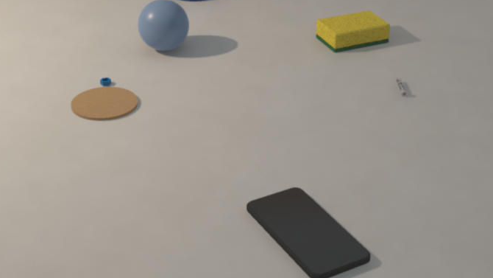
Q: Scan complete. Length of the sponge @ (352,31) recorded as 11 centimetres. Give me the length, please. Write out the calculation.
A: Actual size ~ 11.0 cm, as given
There's nothing to calculate: the length is 11.0 cm.
